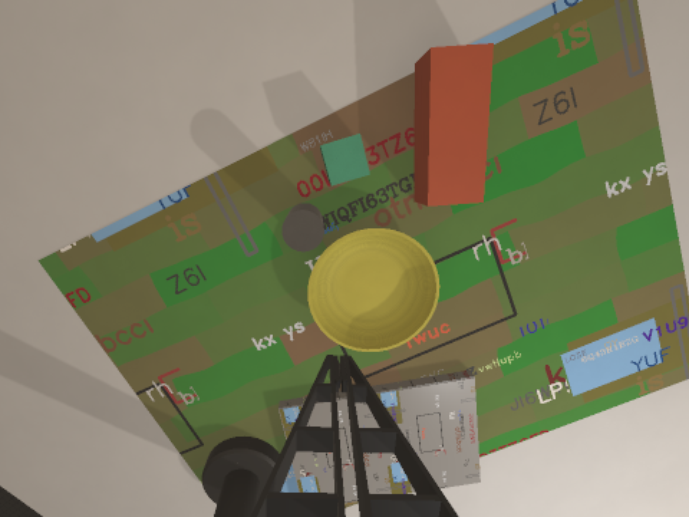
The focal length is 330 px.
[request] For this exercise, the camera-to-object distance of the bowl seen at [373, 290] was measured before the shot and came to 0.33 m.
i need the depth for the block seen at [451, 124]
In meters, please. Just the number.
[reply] 0.261
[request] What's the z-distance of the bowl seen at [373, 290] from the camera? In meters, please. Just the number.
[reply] 0.33
